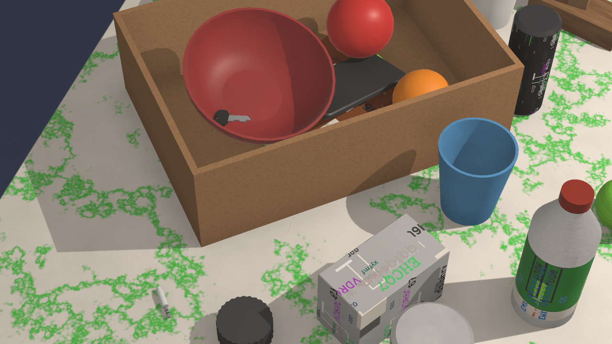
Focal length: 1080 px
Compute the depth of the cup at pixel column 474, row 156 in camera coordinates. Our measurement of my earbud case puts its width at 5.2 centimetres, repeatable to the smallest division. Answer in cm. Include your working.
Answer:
Physical size ≈ 7.6 cm
Opposite edges: (438, 155), (504, 185)
Size in pixels = √((504 − 438)² + (185 − 155)²) = 72 px
Depth = focal length × physical size ÷ size in pixels = 1080 × 7.6 ÷ 72 = 114.0 cm
